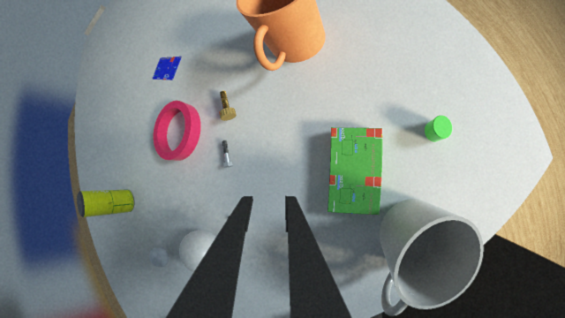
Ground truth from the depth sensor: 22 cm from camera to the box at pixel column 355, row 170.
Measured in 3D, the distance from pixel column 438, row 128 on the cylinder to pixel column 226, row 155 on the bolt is 27.6 cm.
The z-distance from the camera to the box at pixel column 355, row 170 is 22 cm.
